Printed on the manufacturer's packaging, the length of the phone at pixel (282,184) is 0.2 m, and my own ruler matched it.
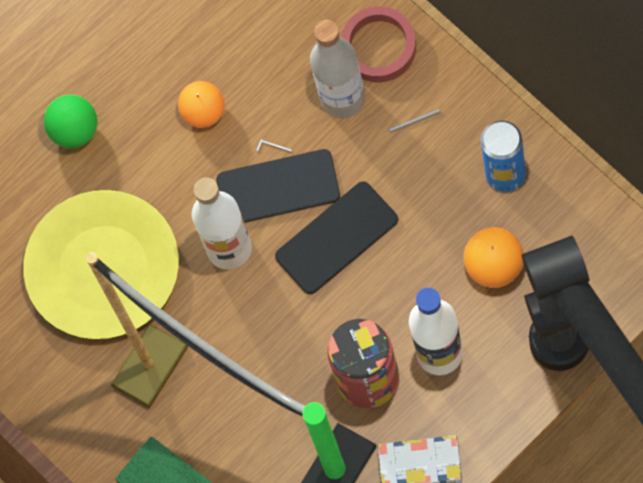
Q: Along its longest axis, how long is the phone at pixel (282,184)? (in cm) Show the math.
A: True span = 20.0 cm, as given
No estimate is needed, so the answer is 20.0 cm.
